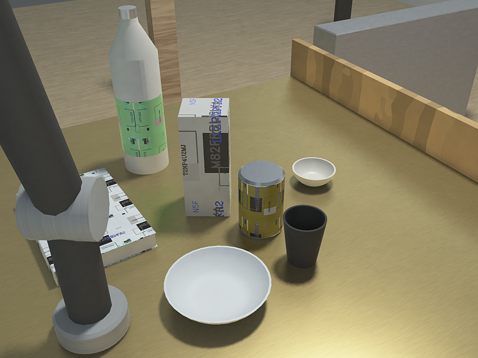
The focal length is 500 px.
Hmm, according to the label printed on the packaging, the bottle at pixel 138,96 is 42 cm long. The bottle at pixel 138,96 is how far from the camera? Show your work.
Physical size = 42.0 cm (given)
Endpoints: (125, 5), (151, 173)
Size in pixels = sqrt((151 - 125)^2 + (173 - 5)^2) = 170 px
Depth = focal length * physical size / size in pixels = 500 * 42.0 / 170 = 123.5 cm
